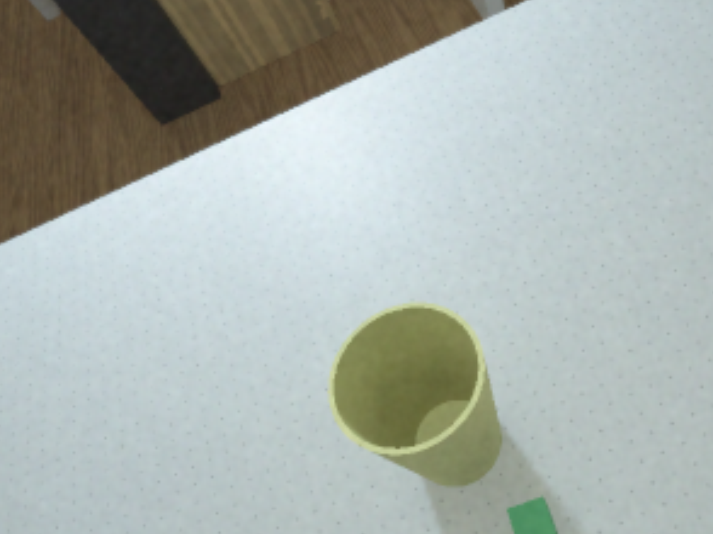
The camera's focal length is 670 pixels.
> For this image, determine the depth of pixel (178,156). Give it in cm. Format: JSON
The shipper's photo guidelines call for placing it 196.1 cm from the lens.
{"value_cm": 199.7}
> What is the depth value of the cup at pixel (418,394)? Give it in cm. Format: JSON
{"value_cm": 41.3}
